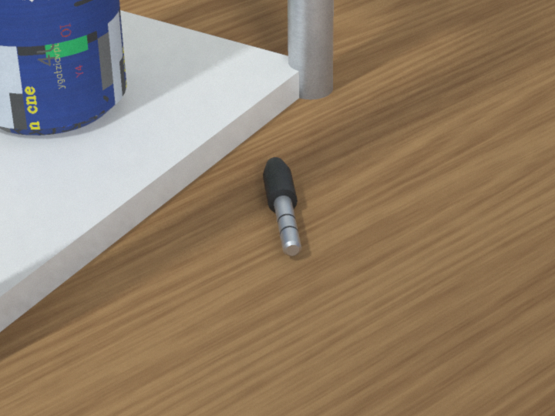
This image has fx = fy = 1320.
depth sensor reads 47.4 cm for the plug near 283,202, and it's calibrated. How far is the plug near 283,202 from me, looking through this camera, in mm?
474 mm.
